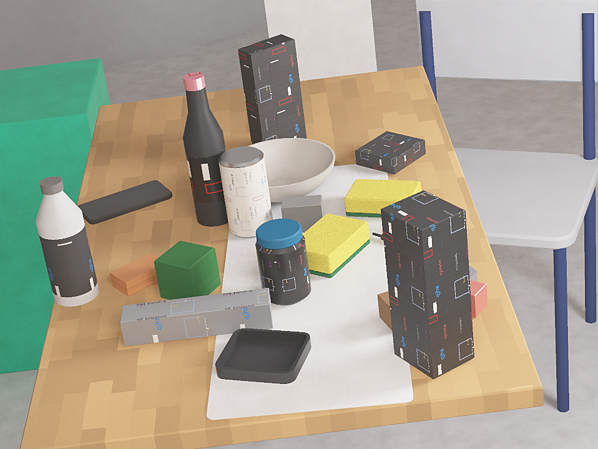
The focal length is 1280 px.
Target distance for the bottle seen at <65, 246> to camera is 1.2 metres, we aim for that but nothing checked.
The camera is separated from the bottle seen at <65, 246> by 1.73 metres.
